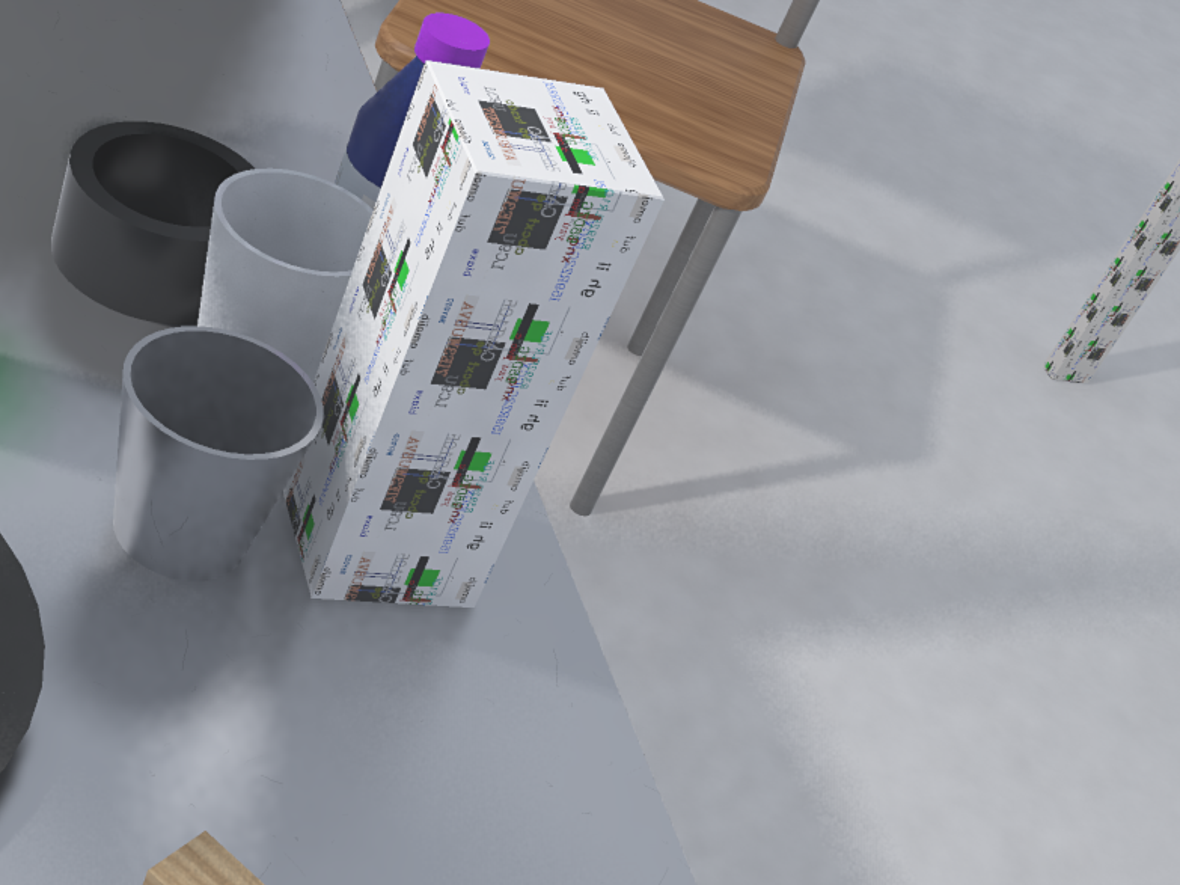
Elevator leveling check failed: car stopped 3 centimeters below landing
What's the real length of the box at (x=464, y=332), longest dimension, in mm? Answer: 222 mm
